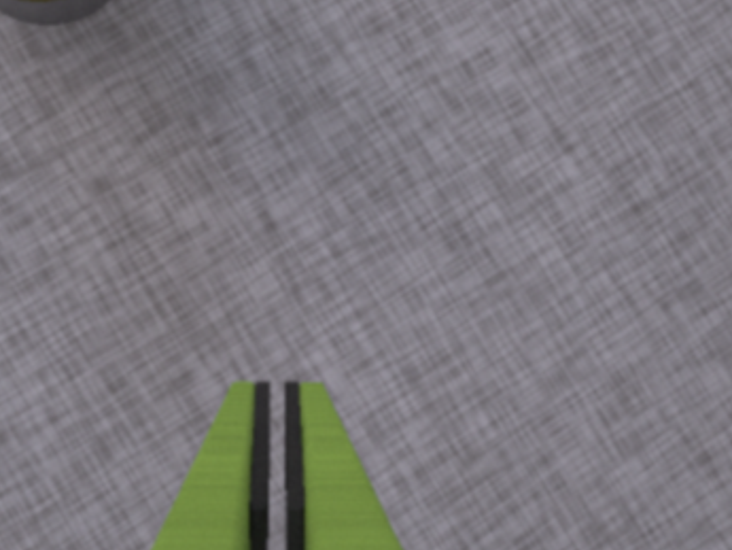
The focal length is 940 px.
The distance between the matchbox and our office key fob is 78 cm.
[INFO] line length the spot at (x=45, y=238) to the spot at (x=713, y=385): 17.1 cm.
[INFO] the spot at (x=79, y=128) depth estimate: 22.3 cm.
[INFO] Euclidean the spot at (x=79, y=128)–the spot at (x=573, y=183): 12.5 cm.
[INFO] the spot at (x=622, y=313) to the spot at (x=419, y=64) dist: 8.2 cm.
